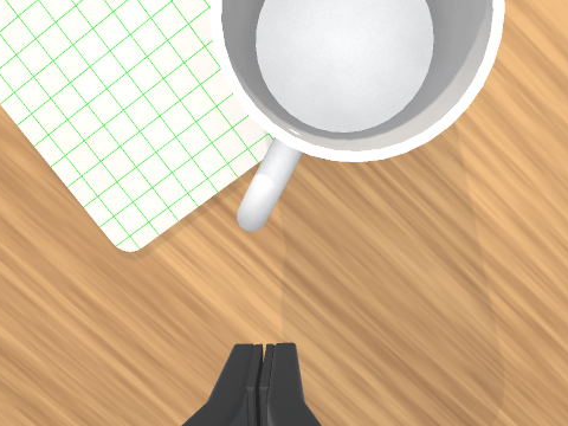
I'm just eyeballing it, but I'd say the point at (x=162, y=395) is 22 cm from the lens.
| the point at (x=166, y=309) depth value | 26.6 cm |
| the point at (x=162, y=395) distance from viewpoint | 27.5 cm |
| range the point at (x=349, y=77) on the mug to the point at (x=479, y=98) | 5.6 cm |
